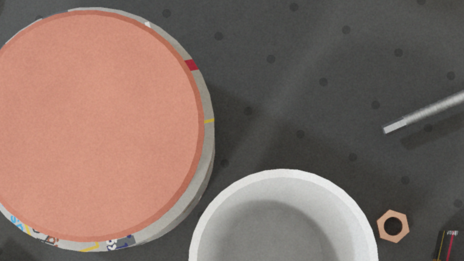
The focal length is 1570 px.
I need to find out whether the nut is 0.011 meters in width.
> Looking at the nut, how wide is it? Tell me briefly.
In reality, the nut is 0.015 meters wide.
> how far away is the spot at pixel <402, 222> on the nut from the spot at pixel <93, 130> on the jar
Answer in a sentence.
Going straight from the spot at pixel <93, 130> on the jar to the spot at pixel <402, 222> on the nut covers 0.187 meters.
